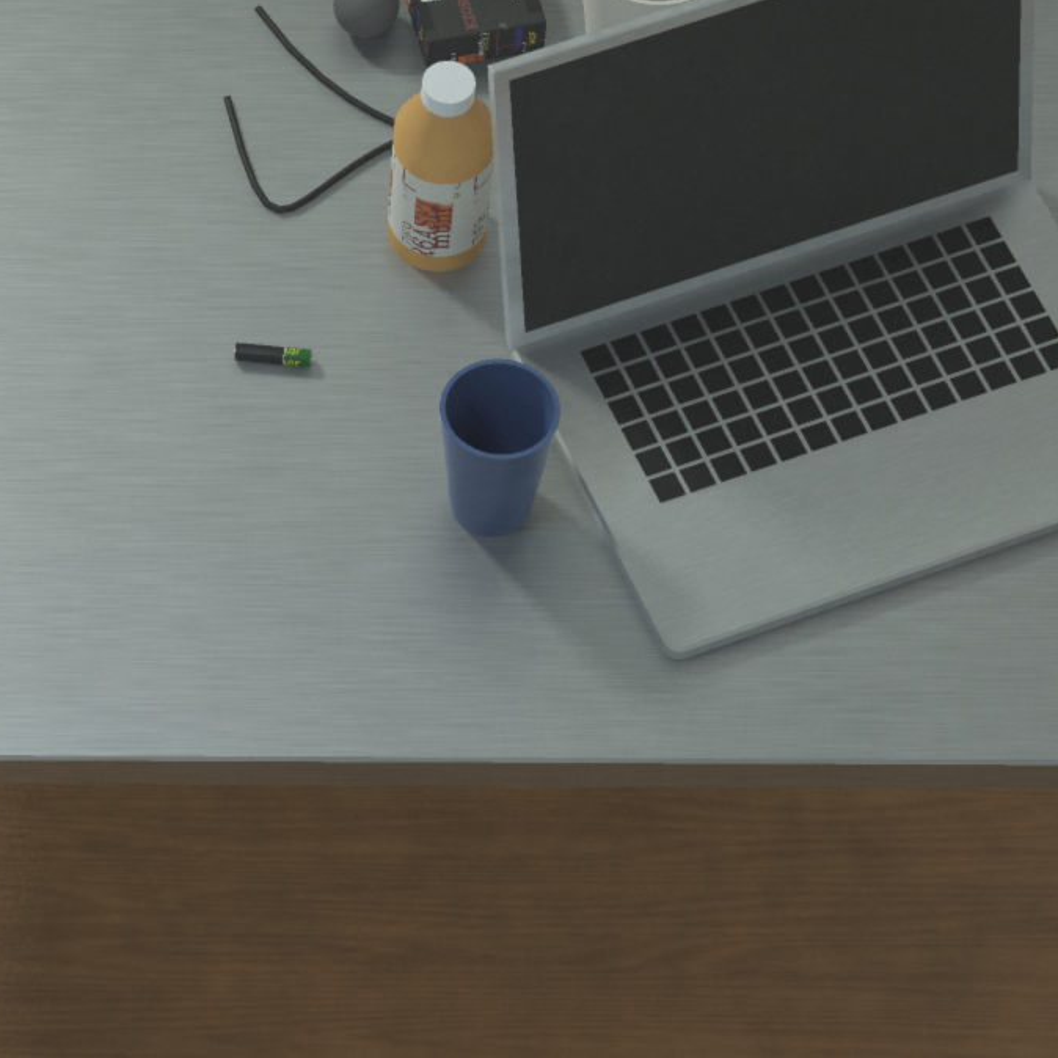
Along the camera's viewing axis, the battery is 3.11 m out.
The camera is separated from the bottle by 3.07 m.
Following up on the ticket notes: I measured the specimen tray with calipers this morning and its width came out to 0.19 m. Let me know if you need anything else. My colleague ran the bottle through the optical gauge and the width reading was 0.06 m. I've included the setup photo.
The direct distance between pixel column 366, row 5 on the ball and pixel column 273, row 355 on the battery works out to 0.25 m.
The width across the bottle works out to 0.06 m.
